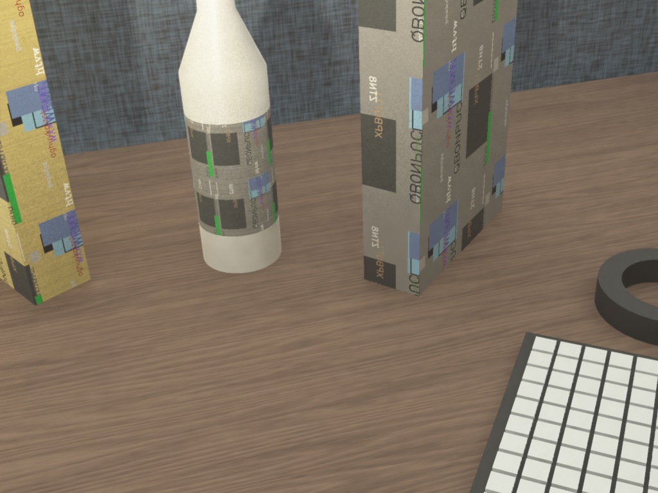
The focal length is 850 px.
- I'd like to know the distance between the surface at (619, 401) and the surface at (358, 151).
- approx 50.2 cm
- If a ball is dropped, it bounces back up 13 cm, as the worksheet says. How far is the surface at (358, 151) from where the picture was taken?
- Roughly 101.9 cm.
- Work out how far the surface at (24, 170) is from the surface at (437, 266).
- I get 36.6 cm.
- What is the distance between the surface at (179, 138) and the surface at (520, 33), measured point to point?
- roughly 48.9 cm
